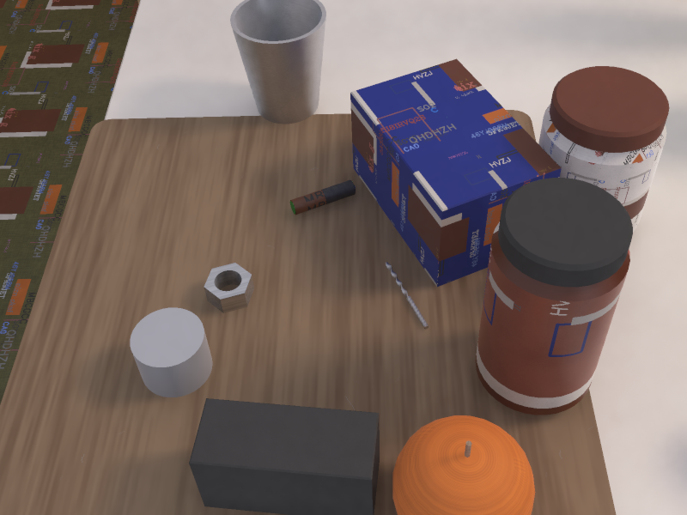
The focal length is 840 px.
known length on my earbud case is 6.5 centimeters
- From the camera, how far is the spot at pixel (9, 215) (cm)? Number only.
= 190
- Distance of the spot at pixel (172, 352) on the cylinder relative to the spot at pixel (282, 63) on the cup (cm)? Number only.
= 22.7
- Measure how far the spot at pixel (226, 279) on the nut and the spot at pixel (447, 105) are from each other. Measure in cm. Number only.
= 17.6
